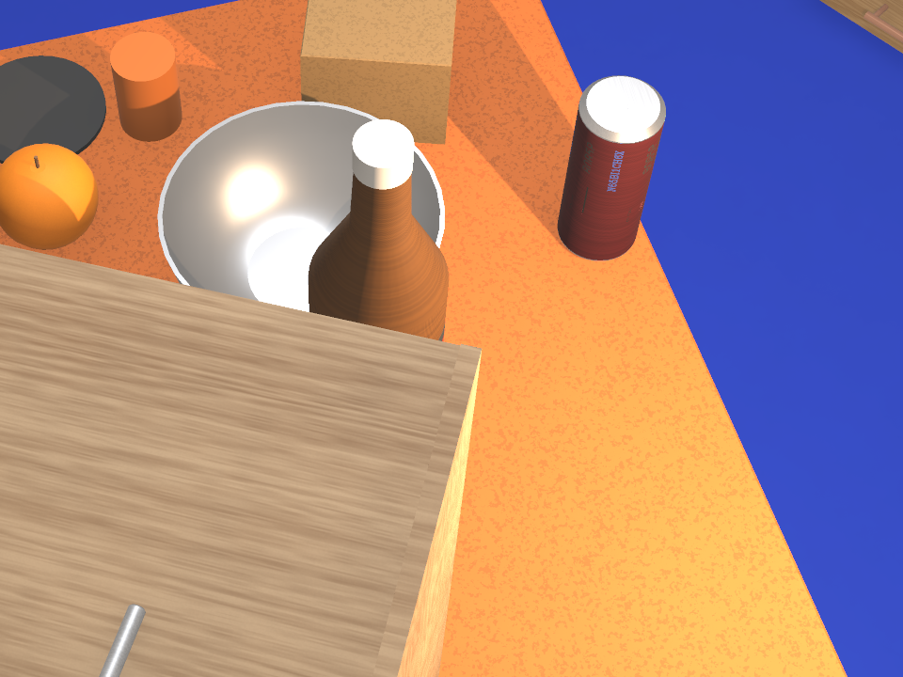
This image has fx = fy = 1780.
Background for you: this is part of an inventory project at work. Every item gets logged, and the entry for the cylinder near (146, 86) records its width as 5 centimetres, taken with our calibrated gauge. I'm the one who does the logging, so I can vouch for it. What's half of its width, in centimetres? 2.5 centimetres.
